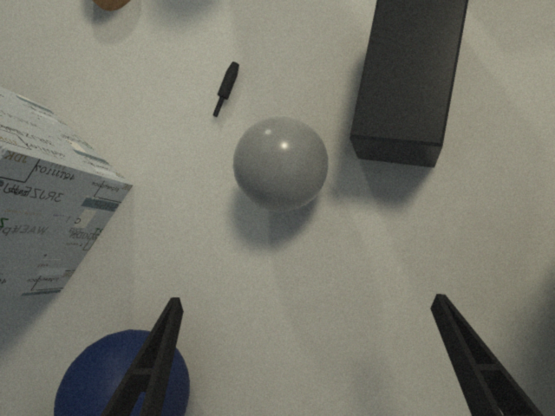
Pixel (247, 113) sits 22.9 cm from the camera.
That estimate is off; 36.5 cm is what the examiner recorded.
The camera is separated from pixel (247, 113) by 36.5 cm.
